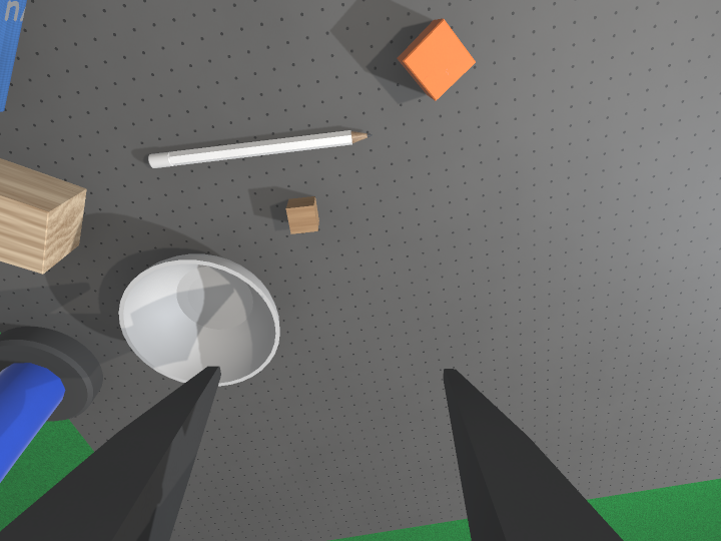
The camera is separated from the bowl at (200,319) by 34 centimetres.
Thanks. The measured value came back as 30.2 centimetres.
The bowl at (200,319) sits 30.2 centimetres from the camera.
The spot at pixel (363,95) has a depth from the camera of 23.7 centimetres.
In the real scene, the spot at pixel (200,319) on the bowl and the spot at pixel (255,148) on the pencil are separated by 13.2 centimetres, point to point.
